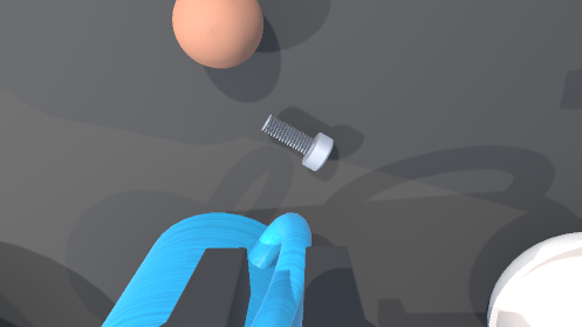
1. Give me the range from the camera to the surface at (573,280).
It's roughly 8.4 in from the lens.
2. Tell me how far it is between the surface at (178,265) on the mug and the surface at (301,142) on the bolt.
roughly 2.7 in
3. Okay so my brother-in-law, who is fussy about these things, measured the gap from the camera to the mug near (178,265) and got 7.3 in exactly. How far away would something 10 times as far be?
That would be 73 in.
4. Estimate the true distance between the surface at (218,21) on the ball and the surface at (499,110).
4.7 in
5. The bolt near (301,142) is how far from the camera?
The camera is 7.7 in from the bolt near (301,142).
